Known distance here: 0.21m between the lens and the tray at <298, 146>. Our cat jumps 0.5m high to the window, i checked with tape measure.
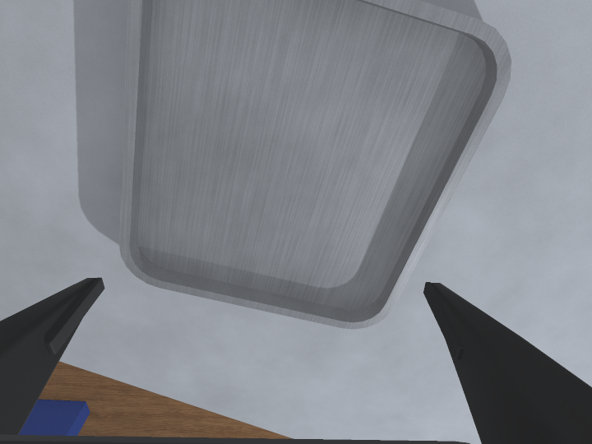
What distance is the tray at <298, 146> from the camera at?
0.21m
